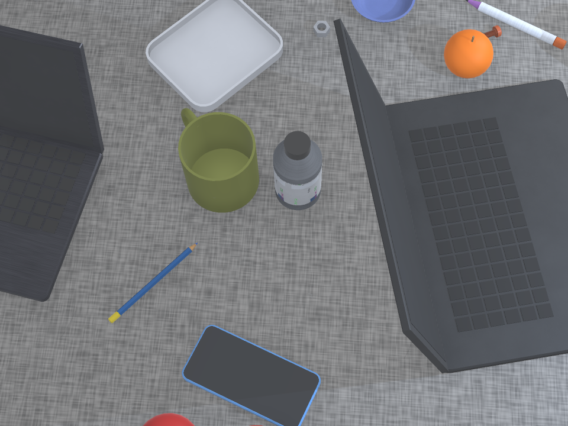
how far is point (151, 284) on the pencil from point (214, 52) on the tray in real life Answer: 32.9cm
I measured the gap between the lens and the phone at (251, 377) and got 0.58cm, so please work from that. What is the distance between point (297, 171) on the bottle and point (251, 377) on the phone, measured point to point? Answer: 23.7cm
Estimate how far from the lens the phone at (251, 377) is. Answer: It looks closer to 104cm, so I'd double-check that 0.58cm.
